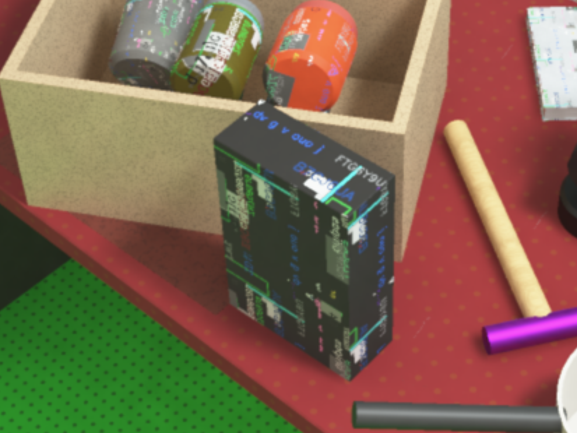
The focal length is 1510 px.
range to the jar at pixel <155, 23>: 1.47 metres.
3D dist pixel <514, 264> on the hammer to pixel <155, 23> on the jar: 0.42 metres.
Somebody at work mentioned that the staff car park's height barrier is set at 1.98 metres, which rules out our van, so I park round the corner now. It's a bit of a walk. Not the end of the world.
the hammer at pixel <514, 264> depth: 1.41 metres.
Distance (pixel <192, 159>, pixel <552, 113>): 0.4 metres.
